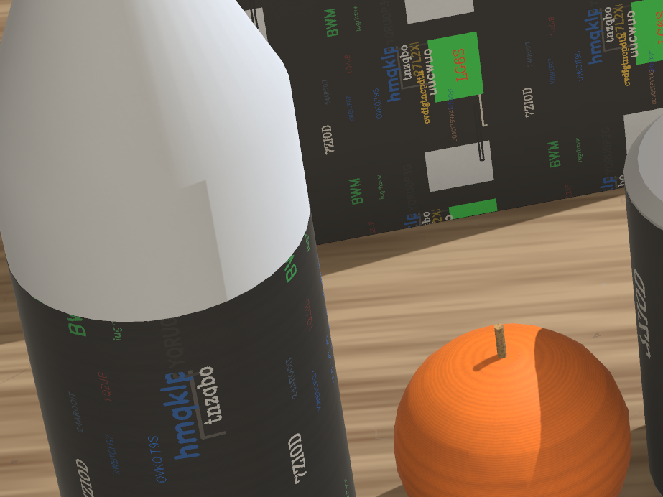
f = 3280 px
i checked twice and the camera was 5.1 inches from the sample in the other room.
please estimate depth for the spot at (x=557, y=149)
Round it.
41 inches
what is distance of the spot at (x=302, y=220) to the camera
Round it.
31 inches
